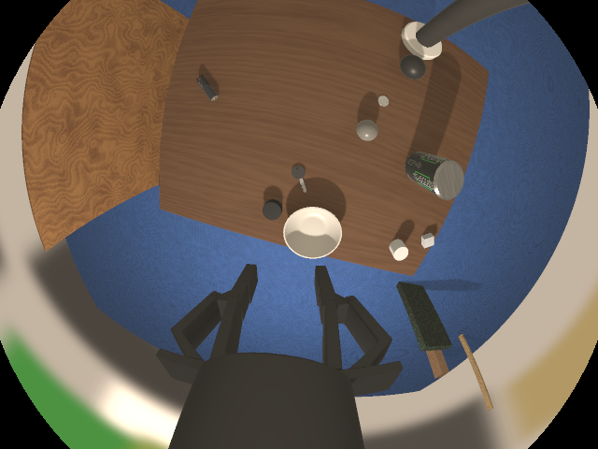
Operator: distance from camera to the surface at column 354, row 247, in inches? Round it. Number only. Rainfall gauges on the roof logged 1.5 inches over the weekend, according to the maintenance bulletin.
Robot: 18
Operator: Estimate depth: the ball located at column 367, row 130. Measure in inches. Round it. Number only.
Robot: 12
